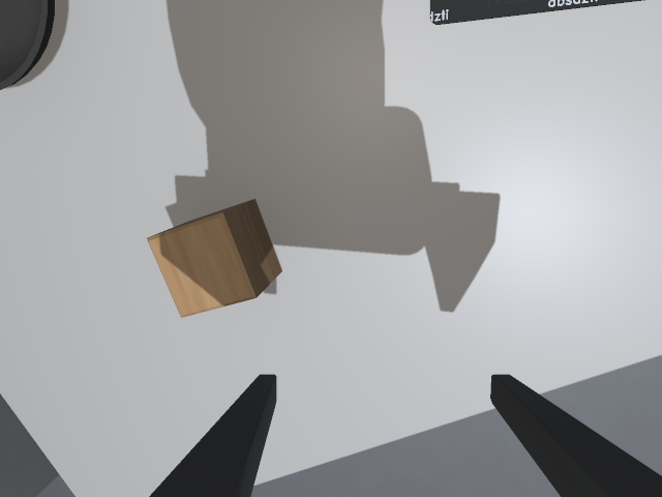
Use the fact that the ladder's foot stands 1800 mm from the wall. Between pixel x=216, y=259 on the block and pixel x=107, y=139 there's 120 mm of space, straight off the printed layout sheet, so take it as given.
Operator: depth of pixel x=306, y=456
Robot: 301 mm.
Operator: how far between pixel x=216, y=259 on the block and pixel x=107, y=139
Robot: 120 mm.
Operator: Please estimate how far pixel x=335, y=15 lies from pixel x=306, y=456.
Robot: 283 mm.
